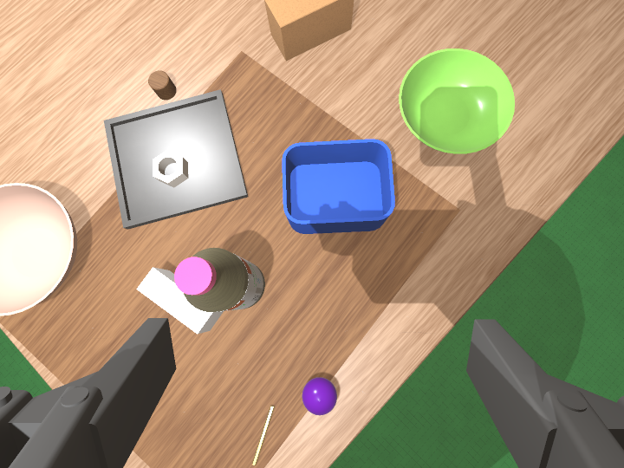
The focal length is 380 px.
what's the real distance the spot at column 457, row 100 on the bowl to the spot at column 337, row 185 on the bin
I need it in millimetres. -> around 199 mm
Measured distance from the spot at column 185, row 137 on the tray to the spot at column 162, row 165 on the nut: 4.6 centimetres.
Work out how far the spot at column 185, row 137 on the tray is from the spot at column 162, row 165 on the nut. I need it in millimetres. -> 46 mm
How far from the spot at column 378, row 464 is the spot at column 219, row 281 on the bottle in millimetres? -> around 977 mm
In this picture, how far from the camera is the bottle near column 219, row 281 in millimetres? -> around 298 mm
